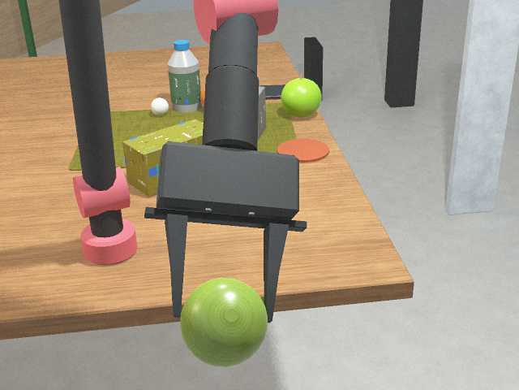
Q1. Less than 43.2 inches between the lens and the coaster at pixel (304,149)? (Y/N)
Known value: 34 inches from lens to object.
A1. Y

